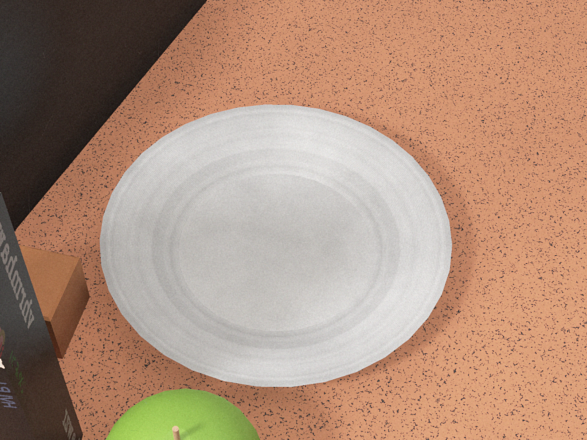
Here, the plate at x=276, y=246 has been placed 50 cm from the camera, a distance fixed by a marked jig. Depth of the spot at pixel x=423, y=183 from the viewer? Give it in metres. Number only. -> 0.509
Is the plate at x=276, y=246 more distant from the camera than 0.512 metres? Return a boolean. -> False
